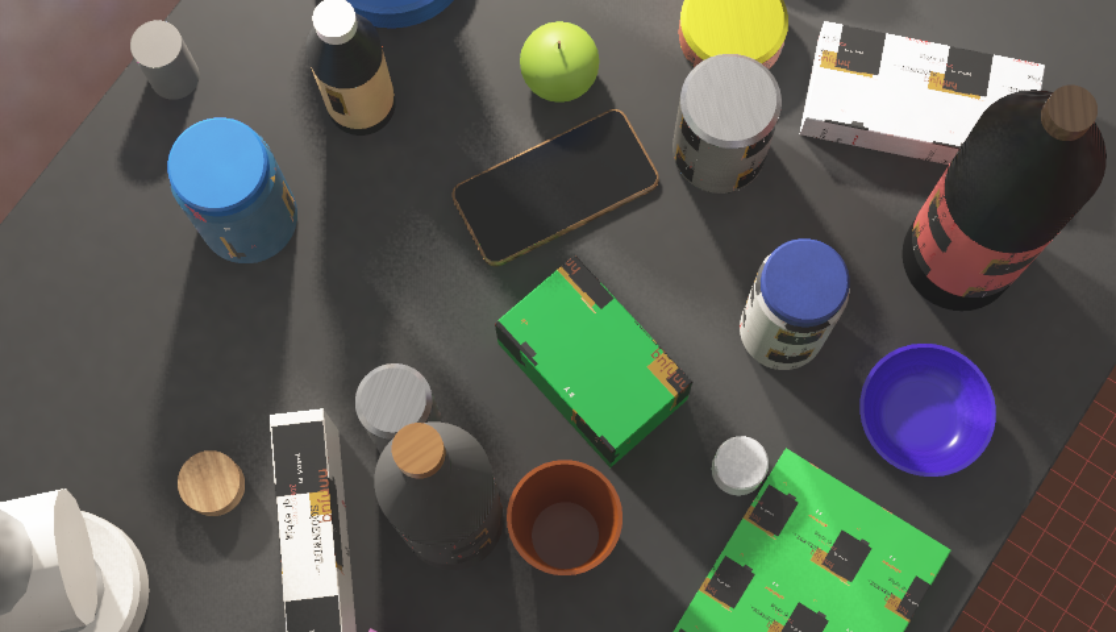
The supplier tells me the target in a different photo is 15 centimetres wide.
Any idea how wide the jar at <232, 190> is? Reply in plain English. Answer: The jar at <232, 190> measures 7.3 centimetres across.
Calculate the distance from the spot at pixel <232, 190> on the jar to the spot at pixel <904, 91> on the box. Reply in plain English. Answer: Straight-line distance, the spot at pixel <232, 190> on the jar to the spot at pixel <904, 91> on the box: 51.9 centimetres.
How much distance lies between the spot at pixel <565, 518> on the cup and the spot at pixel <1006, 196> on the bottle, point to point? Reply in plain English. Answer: From the spot at pixel <565, 518> on the cup to the spot at pixel <1006, 196> on the bottle it is 40.6 centimetres.
